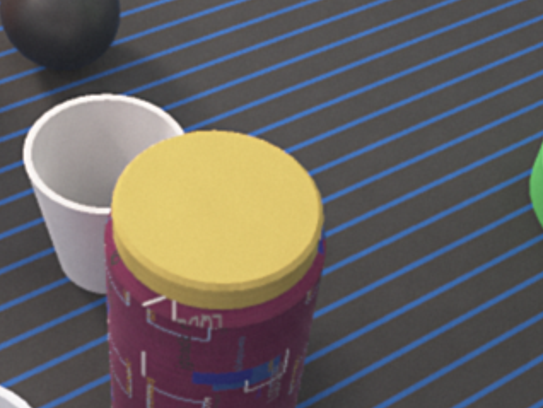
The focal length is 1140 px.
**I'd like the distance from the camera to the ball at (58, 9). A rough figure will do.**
0.63 m

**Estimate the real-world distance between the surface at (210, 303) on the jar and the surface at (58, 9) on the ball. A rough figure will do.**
0.28 m

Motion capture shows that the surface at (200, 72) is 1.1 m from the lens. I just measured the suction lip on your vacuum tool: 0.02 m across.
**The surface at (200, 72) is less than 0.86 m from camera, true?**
no

